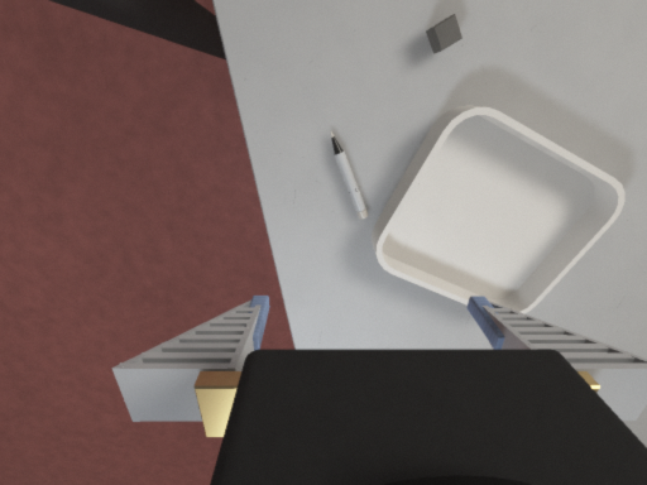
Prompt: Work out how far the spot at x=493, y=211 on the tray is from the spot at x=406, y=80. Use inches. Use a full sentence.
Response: A string stretched from the spot at x=493, y=211 on the tray to the spot at x=406, y=80 would measure 8.6in.

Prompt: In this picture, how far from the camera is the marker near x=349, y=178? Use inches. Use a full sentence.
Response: The camera is separated from the marker near x=349, y=178 by 16.1in.

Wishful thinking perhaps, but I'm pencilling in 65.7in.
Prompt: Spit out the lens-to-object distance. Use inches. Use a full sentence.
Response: The marker near x=349, y=178 sits 16.1in from the camera.

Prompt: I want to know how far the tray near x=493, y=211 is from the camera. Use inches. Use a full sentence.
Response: The depth at the tray near x=493, y=211 is 17.5in.

